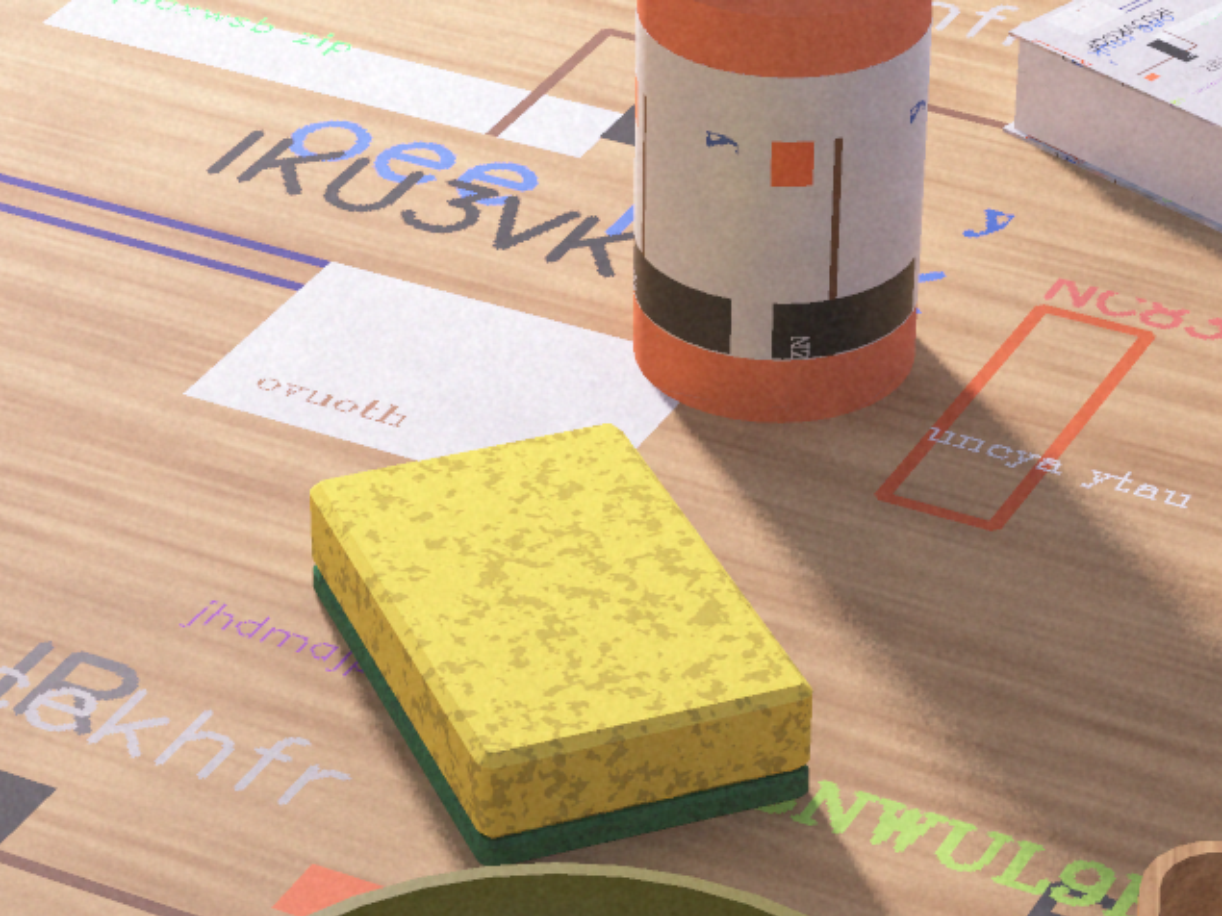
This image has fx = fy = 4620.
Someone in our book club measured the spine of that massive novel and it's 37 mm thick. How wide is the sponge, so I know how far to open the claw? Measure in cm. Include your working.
Distance from the camera ≈ 85.9 cm
Edge pixels: (371, 682), (742, 597)
Apparent span = sqrt((742 - 371)^2 + (682 - 597)^2) = 381 px
Actual span = distance from the camera * apparent span / focal length = 85.9 * 381 / 4620 = 7.1 cm
